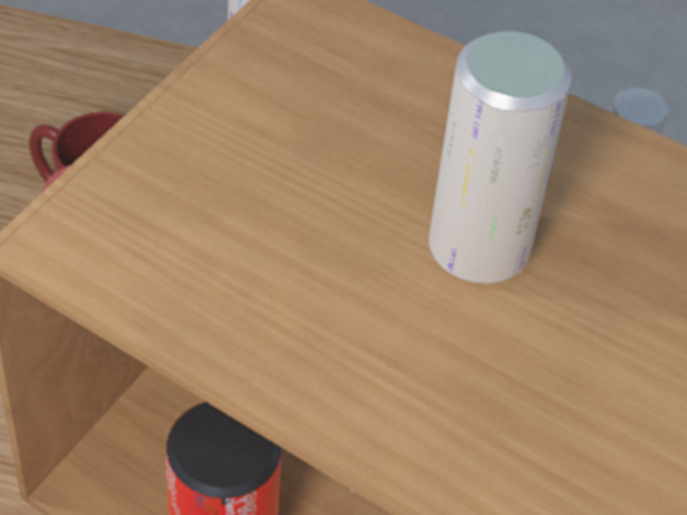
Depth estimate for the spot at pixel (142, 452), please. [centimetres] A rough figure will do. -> 100 cm
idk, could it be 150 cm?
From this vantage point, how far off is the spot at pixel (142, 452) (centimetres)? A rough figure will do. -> 100 cm
